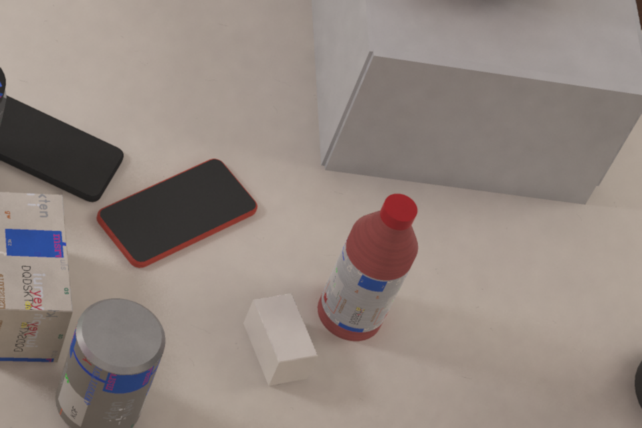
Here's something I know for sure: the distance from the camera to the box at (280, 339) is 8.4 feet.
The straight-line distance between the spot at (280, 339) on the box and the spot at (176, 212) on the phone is 0.8 feet.
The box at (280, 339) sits 8.4 feet from the camera.
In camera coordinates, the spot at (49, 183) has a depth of 8.8 feet.
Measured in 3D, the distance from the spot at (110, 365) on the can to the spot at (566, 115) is 2.4 feet.
